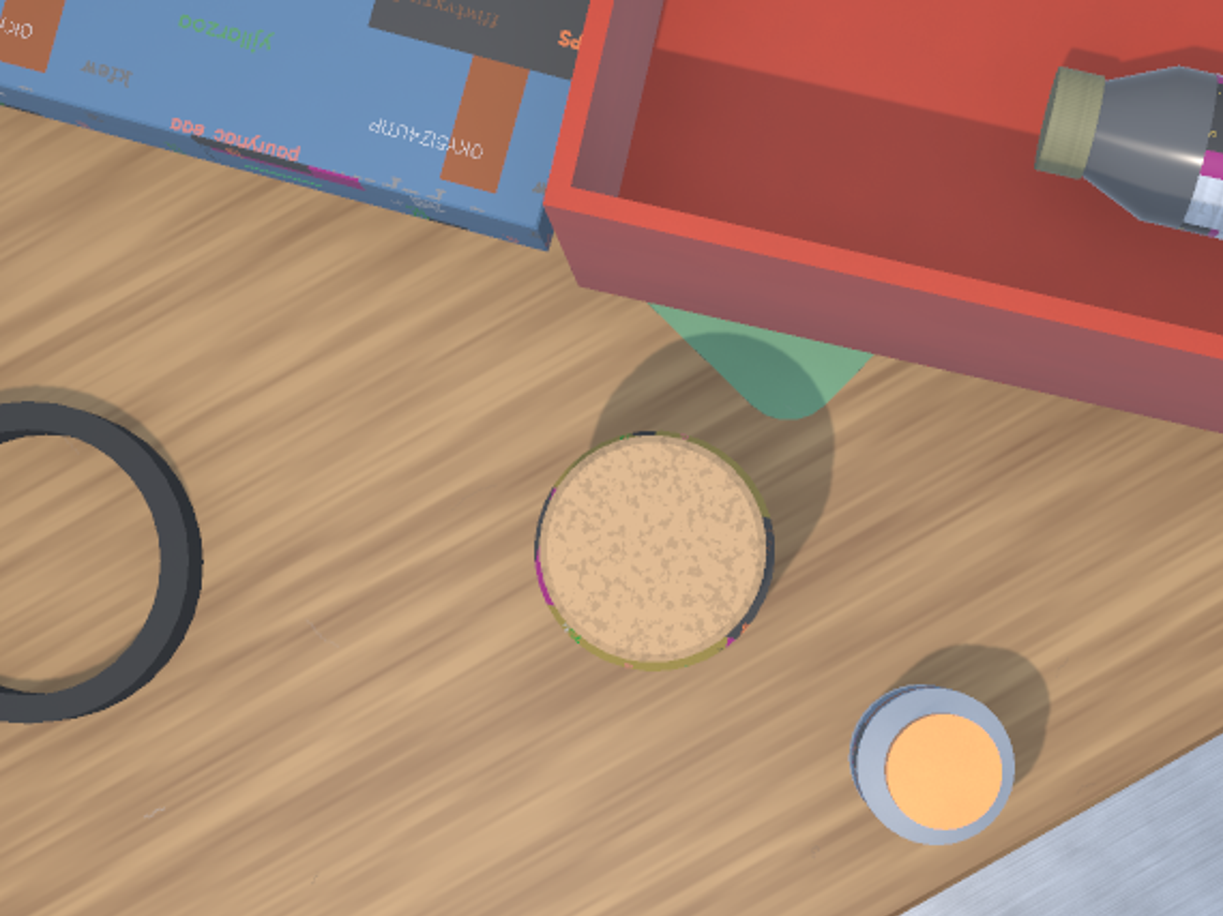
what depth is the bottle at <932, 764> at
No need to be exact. 78 centimeters.
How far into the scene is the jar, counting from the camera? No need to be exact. 74 centimeters.
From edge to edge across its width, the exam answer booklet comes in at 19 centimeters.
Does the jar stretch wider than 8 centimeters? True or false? False.
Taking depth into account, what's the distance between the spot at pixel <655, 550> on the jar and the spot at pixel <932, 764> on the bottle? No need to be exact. 10 centimeters.
